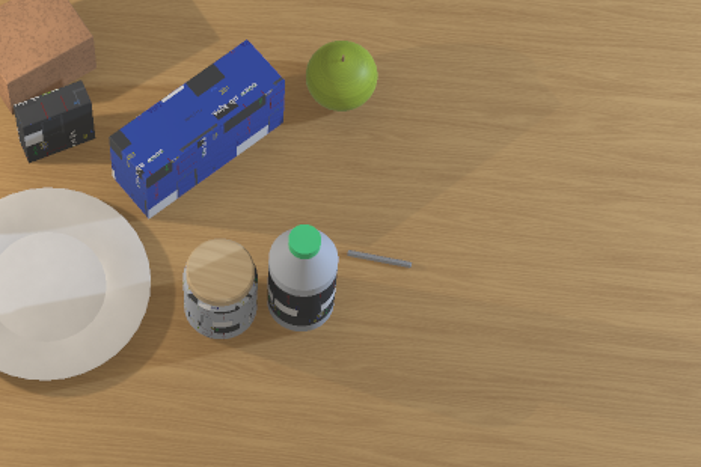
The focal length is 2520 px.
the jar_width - 0.07 metres.
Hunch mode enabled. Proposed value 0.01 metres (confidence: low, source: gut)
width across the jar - 0.07 metres.
